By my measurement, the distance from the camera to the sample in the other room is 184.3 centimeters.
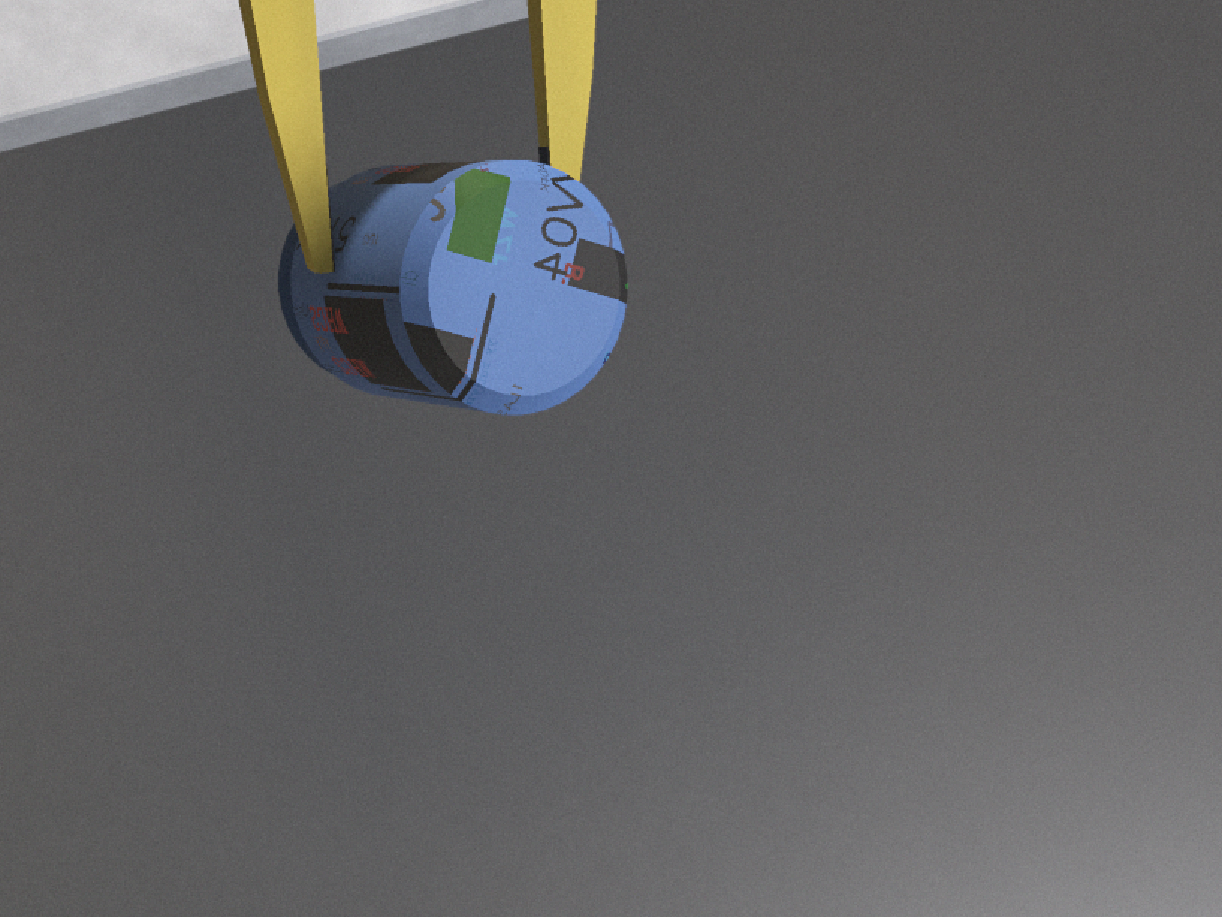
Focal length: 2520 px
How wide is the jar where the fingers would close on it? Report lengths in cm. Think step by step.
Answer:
Depth ~ 72.6 cm
Opposite edges: (452, 162), (452, 406)
Apparent span = 406 - 162 = 244 px
True span = depth * apparent span / focal length = 72.6 * 244 / 2520 = 7.0 cm
